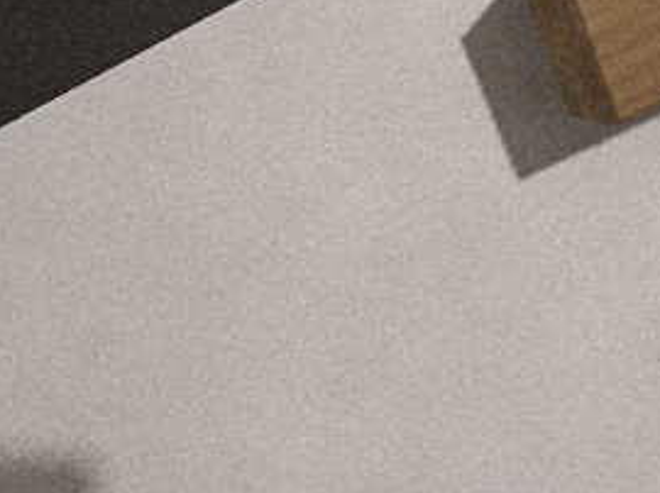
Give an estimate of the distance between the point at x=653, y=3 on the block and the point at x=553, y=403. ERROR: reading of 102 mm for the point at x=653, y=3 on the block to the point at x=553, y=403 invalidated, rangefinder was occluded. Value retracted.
83 mm.
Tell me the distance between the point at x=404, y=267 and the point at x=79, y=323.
68 mm.
